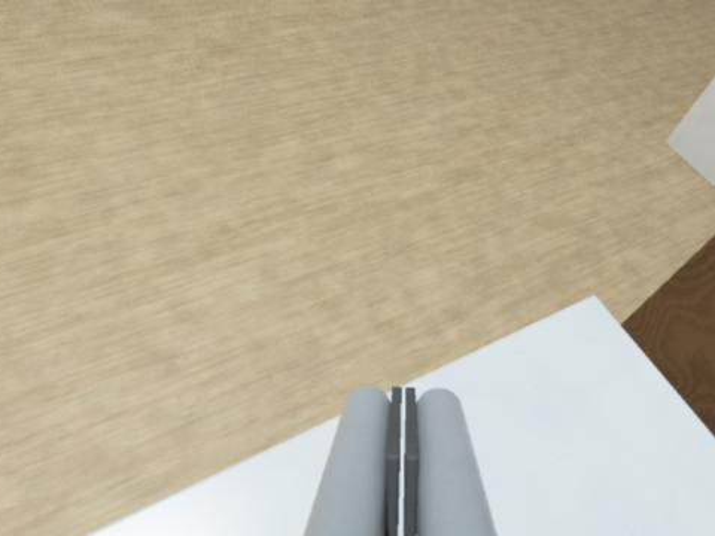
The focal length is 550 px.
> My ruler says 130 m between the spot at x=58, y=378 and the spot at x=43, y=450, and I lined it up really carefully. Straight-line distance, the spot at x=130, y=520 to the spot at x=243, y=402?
803 millimeters
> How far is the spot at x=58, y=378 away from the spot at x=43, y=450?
I think there's been a mix-up: it looks like 130 millimeters, not 130 m.
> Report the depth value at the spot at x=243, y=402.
1042 millimeters
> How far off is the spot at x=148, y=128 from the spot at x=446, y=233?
808 millimeters
